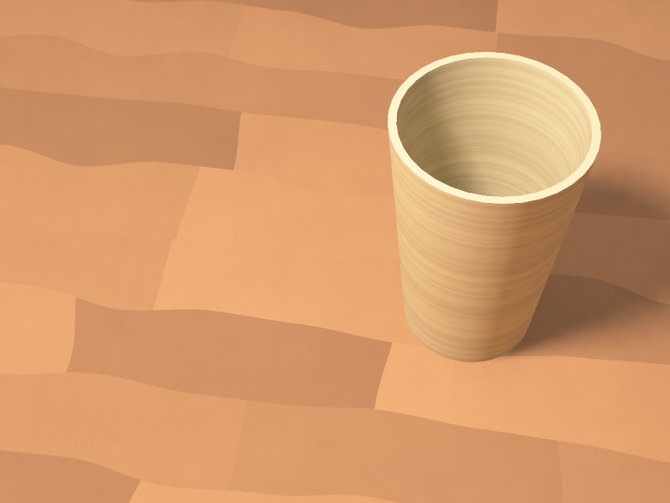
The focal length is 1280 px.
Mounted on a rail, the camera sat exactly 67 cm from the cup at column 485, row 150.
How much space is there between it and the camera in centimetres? 67
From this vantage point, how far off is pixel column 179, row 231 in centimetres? 74.8
